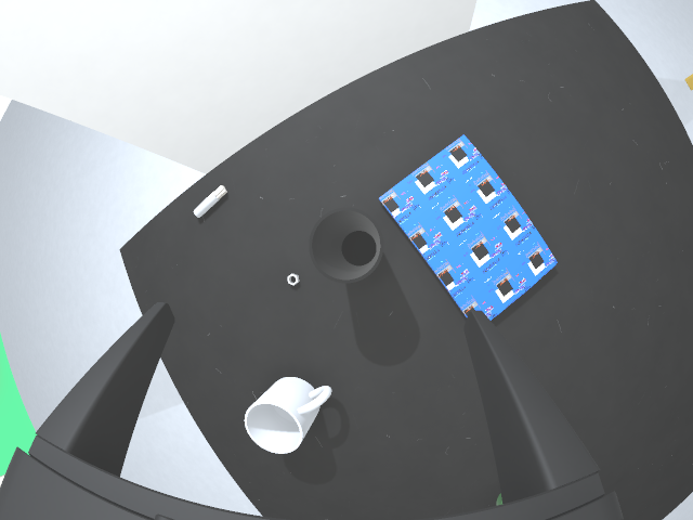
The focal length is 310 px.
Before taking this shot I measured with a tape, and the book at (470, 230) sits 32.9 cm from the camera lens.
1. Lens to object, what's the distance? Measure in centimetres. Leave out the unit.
32.9
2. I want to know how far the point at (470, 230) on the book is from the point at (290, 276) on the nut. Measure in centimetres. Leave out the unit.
22.2
